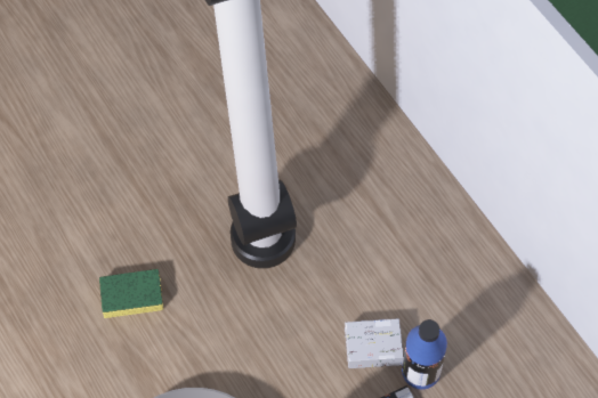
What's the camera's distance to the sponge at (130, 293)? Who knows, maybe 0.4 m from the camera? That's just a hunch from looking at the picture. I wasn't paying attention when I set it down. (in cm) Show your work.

Real size ≈ 9.3 cm
Edges: (100, 297), (160, 289)
Size in pixels = √((160 - 100)² + (297 - 289)²) = 61 px
Focal length ≈ 1430 px
Distance from the camera = focal length · real size / size in pixels = 1430 · 9.3 / 61 = 218.0 cm
